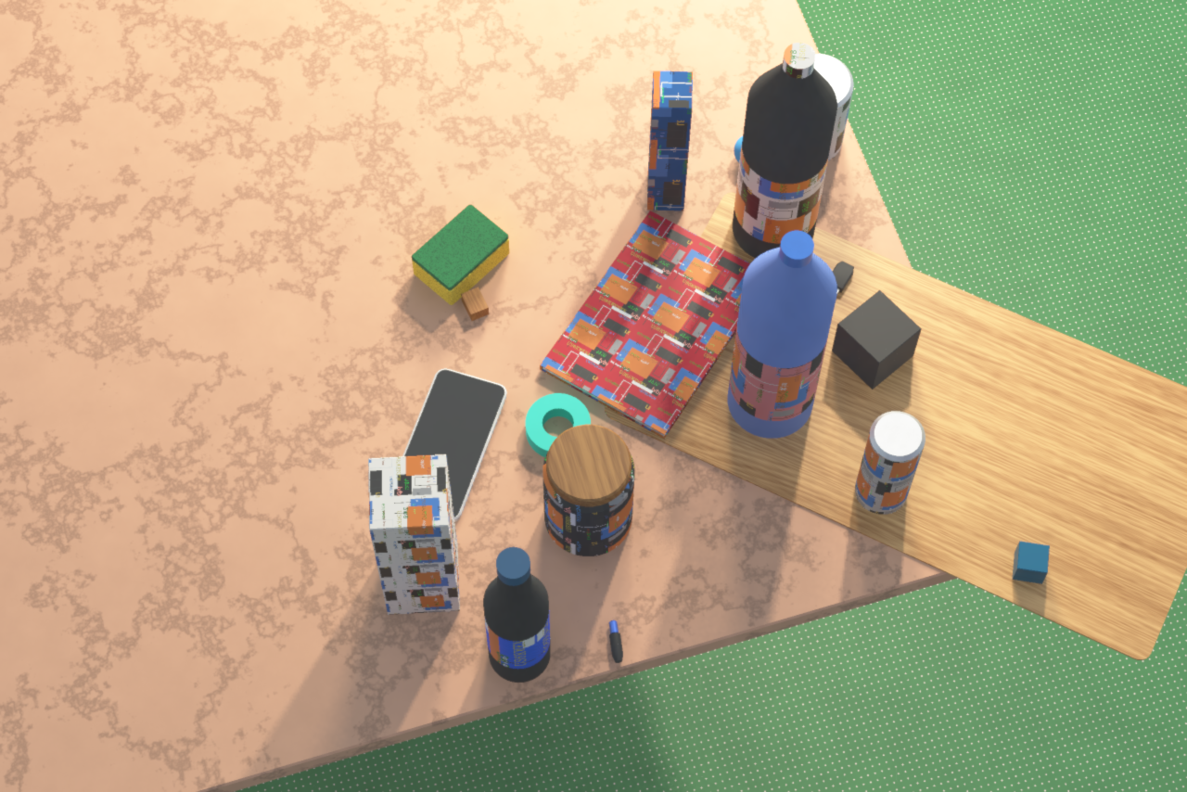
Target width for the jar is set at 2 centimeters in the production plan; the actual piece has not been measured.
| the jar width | 9 centimeters |
